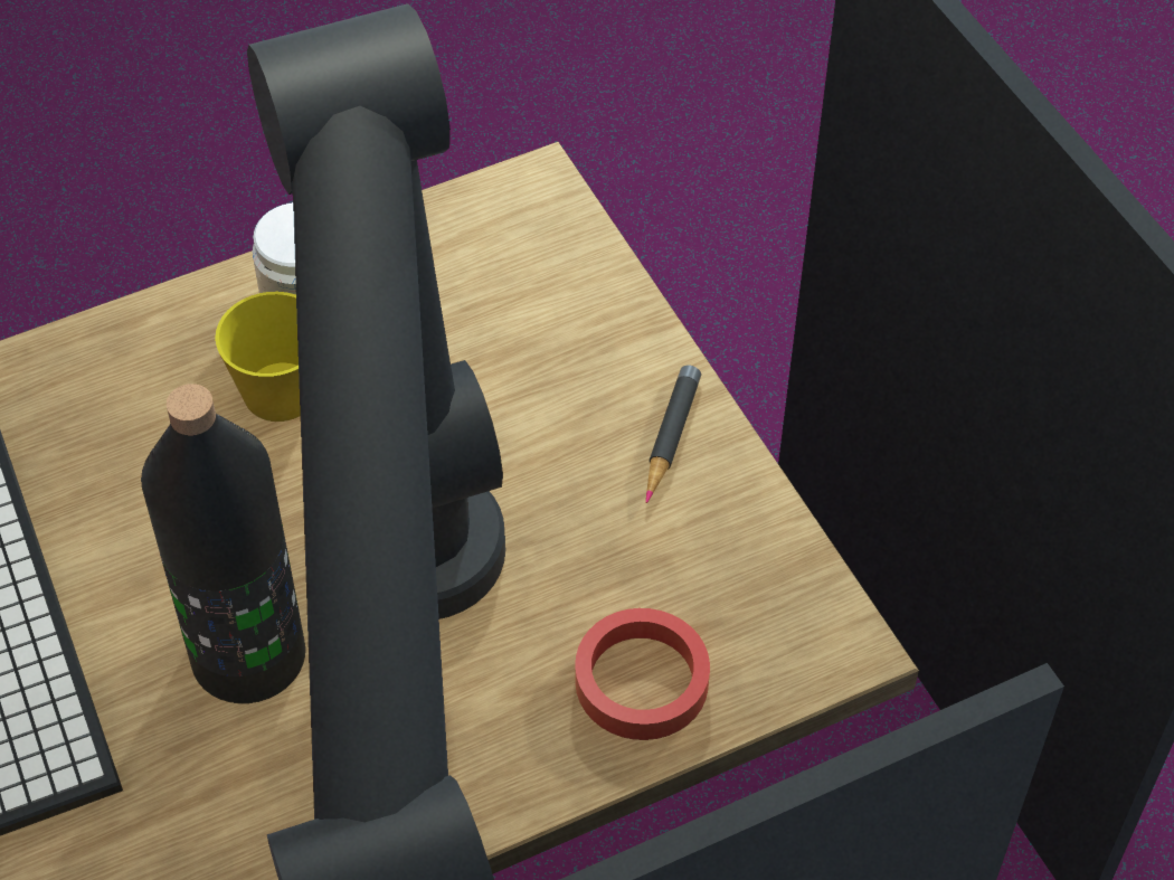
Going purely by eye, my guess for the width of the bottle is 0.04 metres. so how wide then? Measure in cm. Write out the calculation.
Depth ≈ 148.8 cm
Endpoints: (160, 555), (283, 531)
Size in pixels = √((283 − 160)² + (555 − 531)²) = 125 px
Focal length ≈ 2170 px
Actual size = depth × size in pixels / focal length = 148.8 × 125 / 2170 = 8.6 cm
